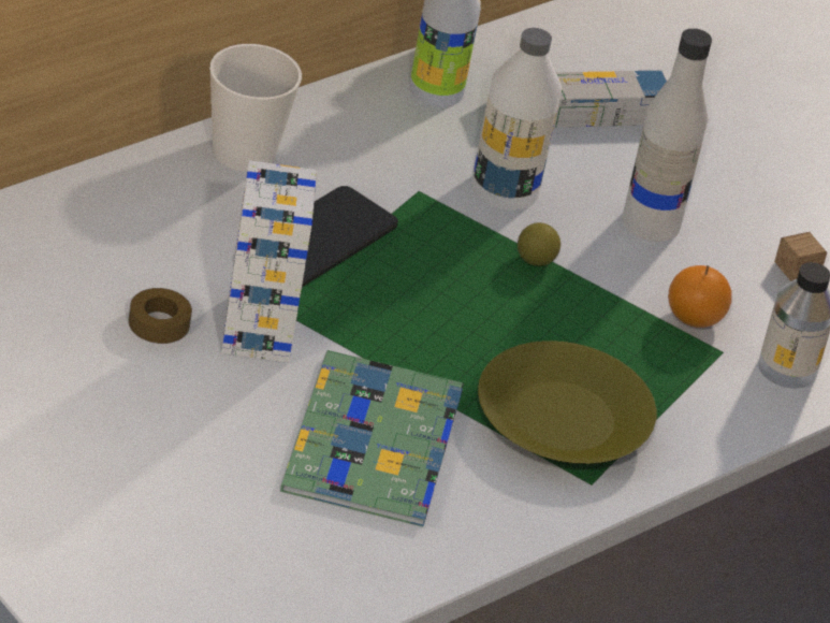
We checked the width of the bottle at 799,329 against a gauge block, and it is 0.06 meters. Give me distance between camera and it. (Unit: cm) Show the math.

True span ≈ 6.0 cm (from the question)
Endpoints: (771, 316), (829, 333)
Apparent span = √((829 - 771)² + (333 - 316)²) = 60 px
Focal length ≈ 3310 px
Distance = focal length · true span / apparent span = 3310 · 6.0 / 60 = 331.0 cm
